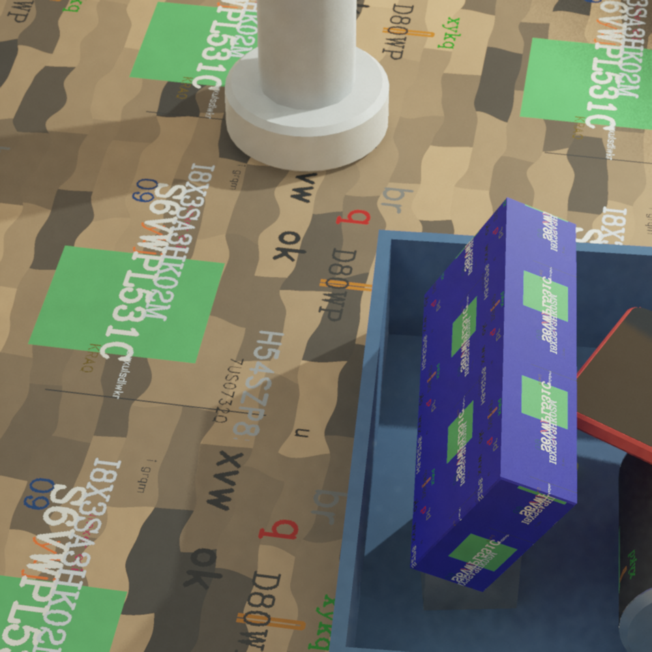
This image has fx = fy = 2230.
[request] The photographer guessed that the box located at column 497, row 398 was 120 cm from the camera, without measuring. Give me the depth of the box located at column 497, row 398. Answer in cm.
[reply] 103.8 cm
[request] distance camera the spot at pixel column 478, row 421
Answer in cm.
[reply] 105 cm
